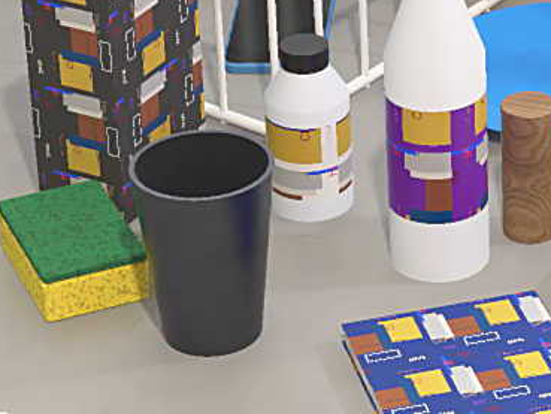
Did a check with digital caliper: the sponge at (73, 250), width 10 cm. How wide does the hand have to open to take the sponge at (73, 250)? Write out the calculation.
Real size ≈ 10.0 cm (given)
There's nothing to calculate: the width is 10.0 cm.
